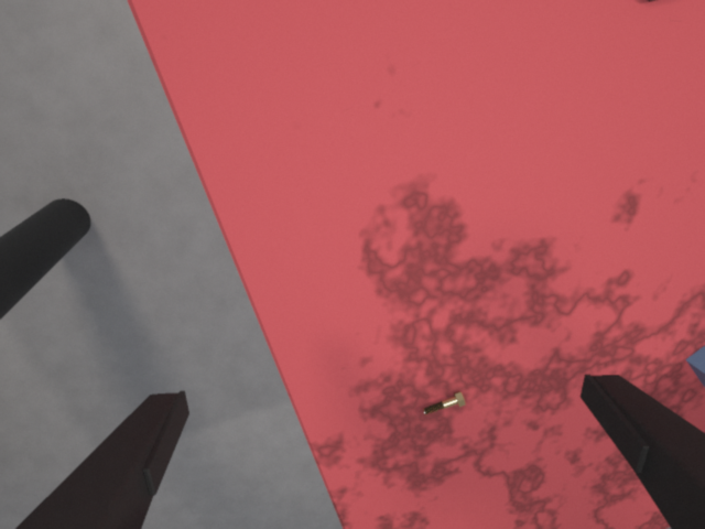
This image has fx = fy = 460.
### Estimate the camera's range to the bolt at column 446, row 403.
27.5 centimeters.

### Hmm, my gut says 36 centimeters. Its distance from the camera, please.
27.5 centimeters.

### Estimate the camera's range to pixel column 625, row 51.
21.3 centimeters.

